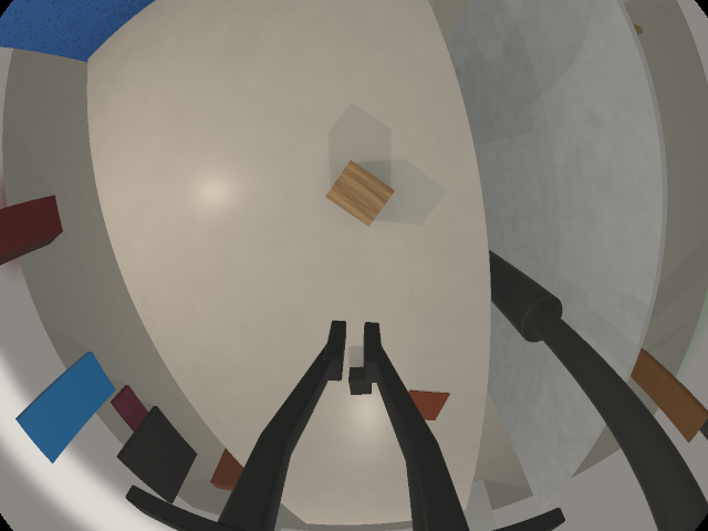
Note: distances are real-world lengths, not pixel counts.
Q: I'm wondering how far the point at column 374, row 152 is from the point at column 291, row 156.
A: 107 millimetres
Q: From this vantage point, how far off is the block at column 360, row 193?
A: 287 millimetres
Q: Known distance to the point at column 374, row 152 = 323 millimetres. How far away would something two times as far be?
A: 646 millimetres
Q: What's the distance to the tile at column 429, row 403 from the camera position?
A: 454 millimetres
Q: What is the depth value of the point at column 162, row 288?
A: 403 millimetres
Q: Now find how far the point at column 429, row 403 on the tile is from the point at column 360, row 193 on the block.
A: 404 millimetres
